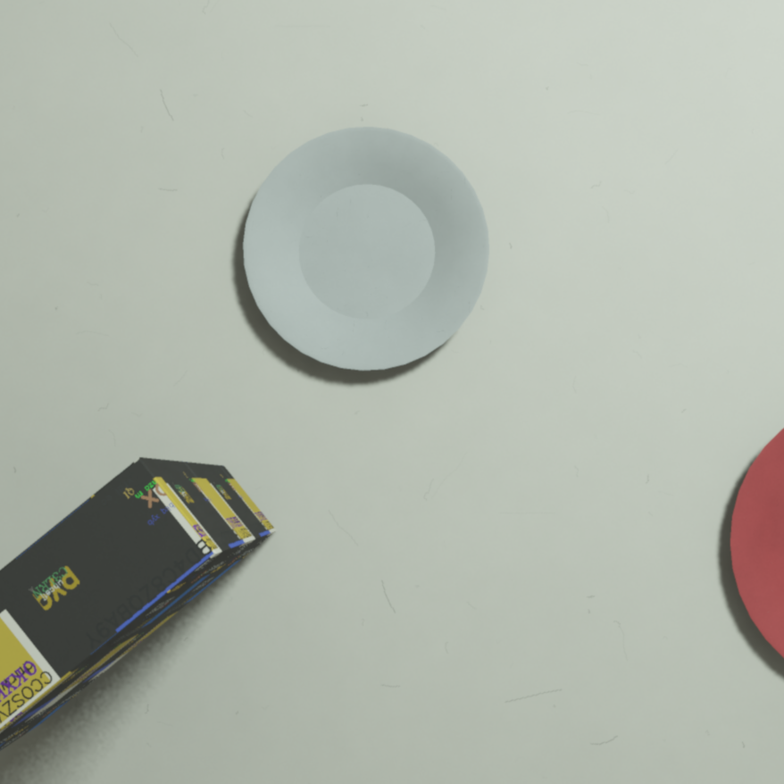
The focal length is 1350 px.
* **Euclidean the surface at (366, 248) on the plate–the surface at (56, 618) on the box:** 15in
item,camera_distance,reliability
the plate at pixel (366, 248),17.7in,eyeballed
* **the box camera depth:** 23.4in
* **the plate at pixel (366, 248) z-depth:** 35.3in
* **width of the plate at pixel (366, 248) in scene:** 6.3in
